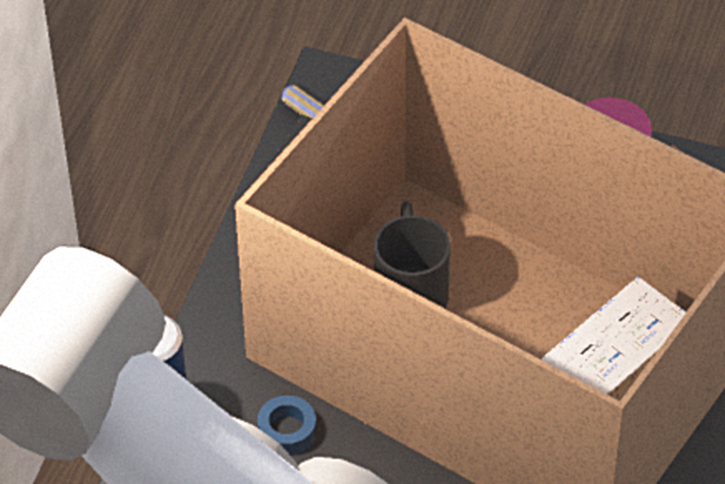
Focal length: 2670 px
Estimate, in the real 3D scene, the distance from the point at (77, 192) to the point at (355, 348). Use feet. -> About 3.9 ft.
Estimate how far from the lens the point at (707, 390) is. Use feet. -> About 7.7 ft.
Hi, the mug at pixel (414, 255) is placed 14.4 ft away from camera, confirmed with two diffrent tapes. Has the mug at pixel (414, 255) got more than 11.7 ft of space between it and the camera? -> Yep.
